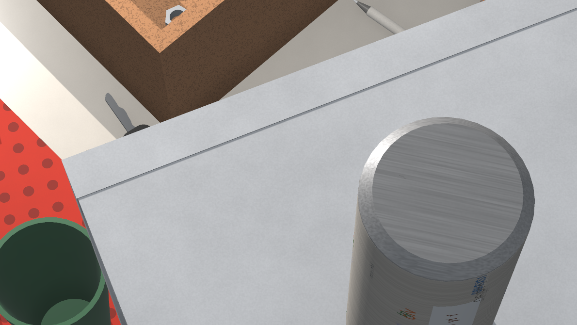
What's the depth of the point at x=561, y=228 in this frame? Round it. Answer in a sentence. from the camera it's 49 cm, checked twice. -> It's 49 cm away.
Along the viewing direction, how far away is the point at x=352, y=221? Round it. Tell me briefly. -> Depth: 49 cm.
